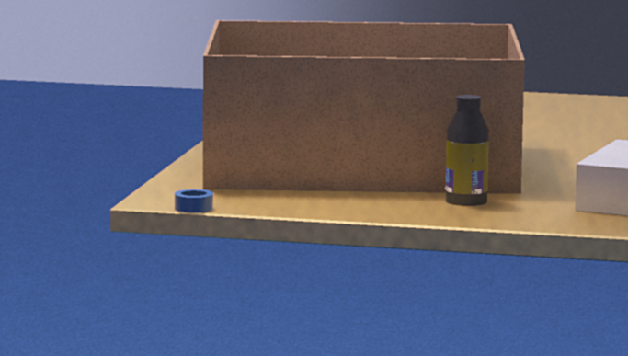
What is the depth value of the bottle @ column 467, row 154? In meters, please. 3.33 meters
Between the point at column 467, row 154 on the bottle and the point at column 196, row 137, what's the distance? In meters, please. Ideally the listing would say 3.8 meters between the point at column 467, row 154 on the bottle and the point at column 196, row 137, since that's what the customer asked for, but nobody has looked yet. 4.15 meters
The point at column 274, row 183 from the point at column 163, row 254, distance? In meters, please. 2.7 meters
